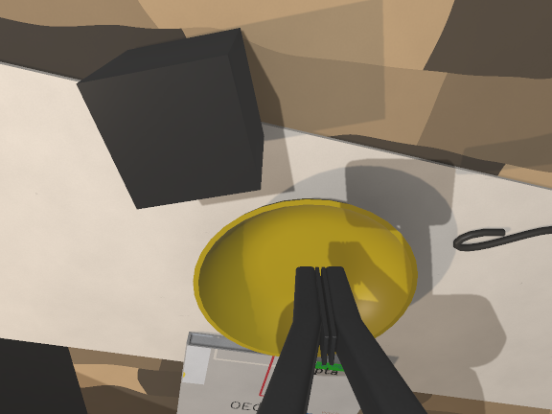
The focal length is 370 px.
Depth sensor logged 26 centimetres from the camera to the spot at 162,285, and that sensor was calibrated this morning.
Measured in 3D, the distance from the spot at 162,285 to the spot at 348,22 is 20 centimetres.
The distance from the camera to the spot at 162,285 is 26 centimetres.
